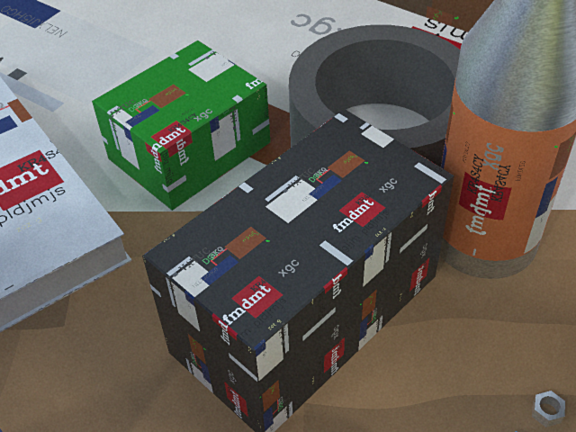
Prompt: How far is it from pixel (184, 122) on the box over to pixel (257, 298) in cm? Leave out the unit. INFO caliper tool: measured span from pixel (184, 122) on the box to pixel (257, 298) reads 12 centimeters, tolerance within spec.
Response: 12

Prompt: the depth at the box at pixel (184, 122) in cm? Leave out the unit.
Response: 33.9

